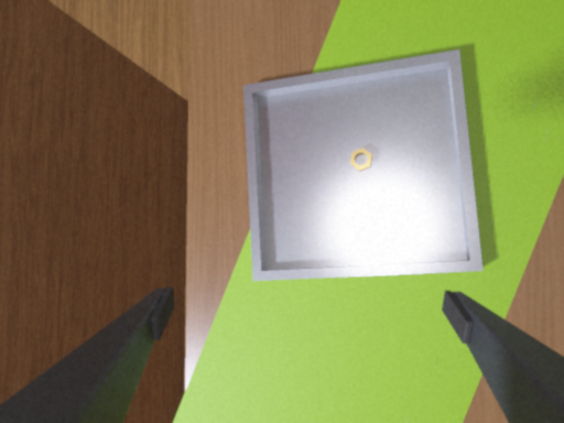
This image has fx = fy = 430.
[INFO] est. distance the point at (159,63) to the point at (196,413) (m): 1.1
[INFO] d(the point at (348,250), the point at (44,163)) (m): 0.56
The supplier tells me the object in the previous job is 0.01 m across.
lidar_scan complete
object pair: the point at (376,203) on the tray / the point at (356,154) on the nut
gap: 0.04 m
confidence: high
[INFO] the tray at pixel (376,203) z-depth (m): 0.33
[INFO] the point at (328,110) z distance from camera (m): 0.34
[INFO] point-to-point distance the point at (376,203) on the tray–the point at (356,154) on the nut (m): 0.04
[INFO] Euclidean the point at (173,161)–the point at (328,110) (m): 0.75
